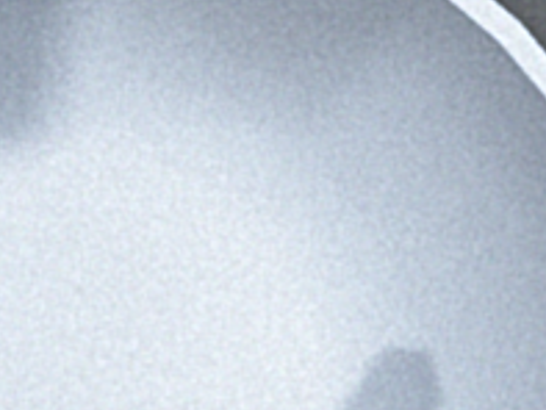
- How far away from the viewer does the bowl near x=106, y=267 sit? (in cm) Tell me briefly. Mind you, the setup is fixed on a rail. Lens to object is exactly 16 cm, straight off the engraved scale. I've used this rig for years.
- The answer is 16 centimeters.
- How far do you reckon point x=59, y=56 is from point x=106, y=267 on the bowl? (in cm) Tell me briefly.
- I get 2.7 centimeters.
